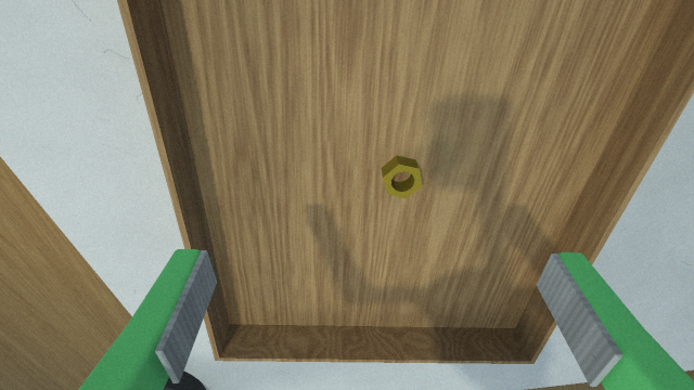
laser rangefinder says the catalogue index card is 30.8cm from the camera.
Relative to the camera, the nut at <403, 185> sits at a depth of 19.7cm.
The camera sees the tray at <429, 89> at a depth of 17.2cm.
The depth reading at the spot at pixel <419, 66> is 16.6cm.
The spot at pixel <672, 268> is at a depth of 24.8cm.
